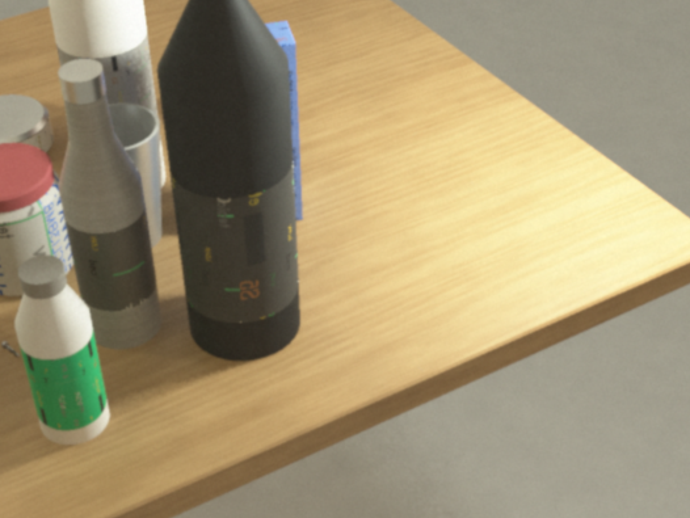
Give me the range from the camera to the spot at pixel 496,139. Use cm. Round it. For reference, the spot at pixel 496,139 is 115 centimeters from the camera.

The z-distance from the camera to the spot at pixel 496,139 is 115 centimeters.

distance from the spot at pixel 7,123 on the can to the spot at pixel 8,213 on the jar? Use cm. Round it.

Straight-line distance, the spot at pixel 7,123 on the can to the spot at pixel 8,213 on the jar: 22 centimeters.

